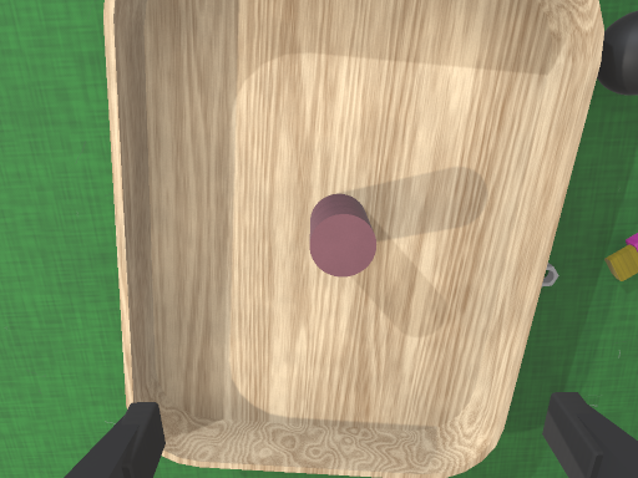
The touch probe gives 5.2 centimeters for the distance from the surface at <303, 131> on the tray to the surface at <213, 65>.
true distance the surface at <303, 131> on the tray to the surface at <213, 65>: 5.2 centimeters
